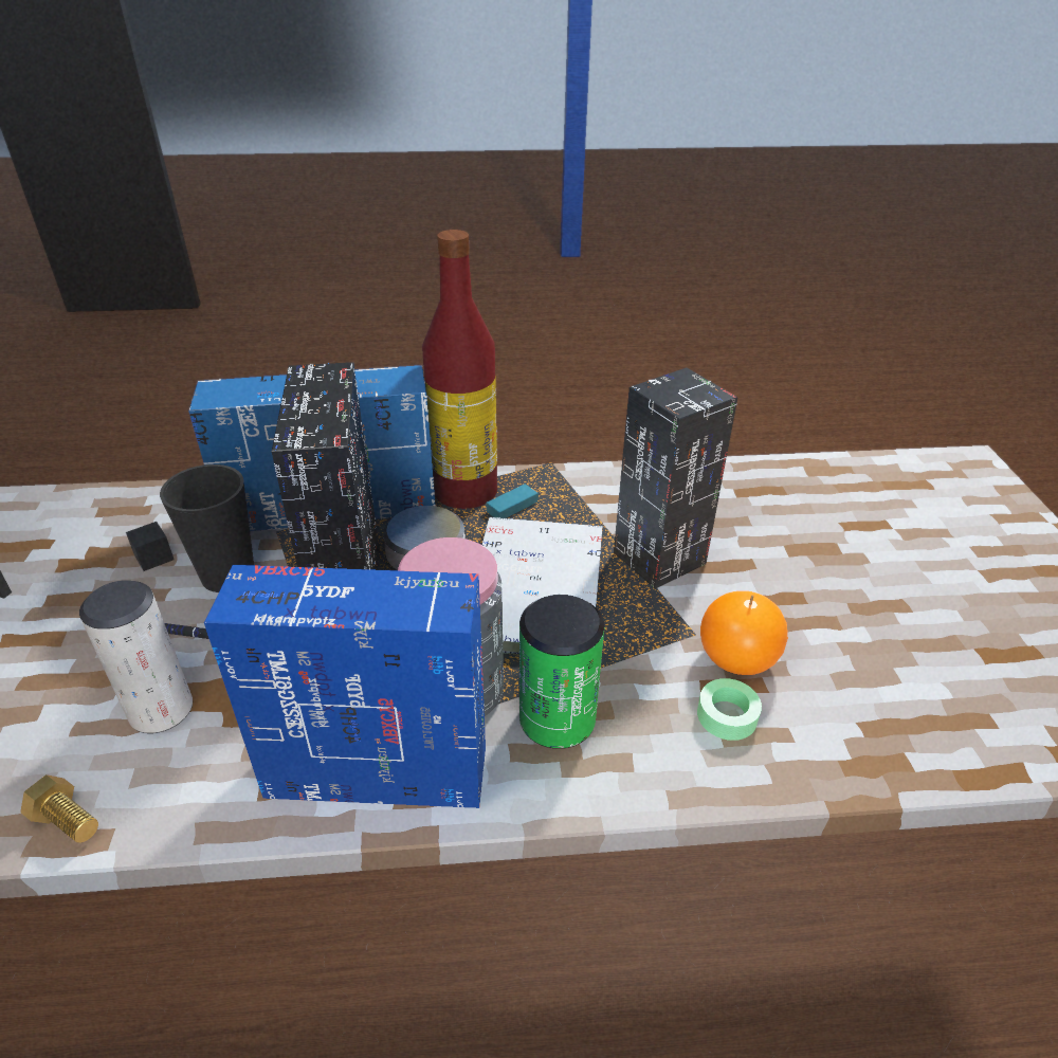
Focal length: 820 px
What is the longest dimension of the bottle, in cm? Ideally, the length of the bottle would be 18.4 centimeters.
30.4 centimeters

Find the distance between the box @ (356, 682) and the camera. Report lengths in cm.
55.7 centimeters

